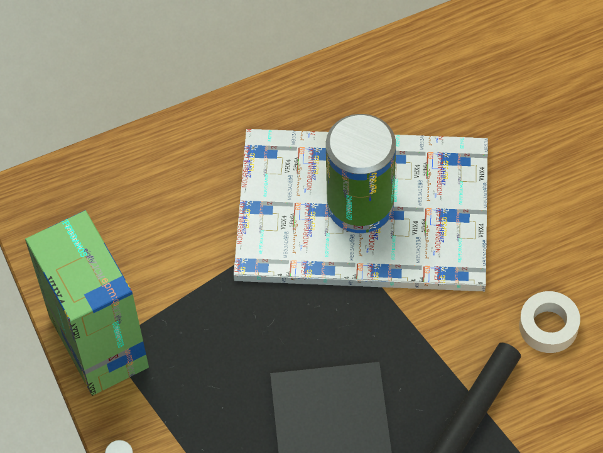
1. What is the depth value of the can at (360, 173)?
~1.76 metres.
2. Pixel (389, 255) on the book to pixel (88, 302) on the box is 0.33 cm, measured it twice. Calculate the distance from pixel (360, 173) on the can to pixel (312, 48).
~1.16 metres.
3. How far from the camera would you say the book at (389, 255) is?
~1.85 metres.
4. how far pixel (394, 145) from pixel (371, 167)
~0.03 metres.
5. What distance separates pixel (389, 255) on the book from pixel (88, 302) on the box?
That 0.33 cm doesn't fit this picture. I'd estimate 0.33 metres.
